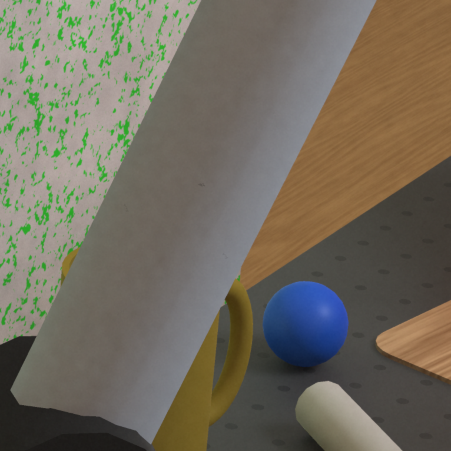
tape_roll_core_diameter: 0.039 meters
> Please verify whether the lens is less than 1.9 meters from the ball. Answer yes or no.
yes
